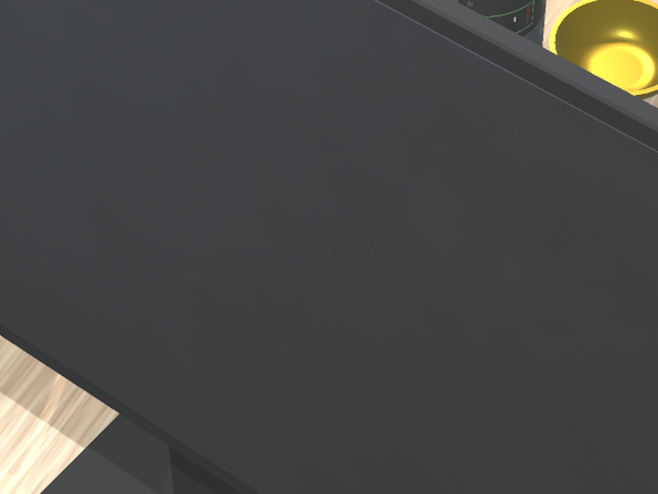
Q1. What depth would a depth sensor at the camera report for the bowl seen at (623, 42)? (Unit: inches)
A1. around 55.2 inches

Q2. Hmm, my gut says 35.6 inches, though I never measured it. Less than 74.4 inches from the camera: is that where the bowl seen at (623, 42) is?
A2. yes

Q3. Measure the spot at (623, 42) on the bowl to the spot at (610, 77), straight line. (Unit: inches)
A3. around 1.1 inches

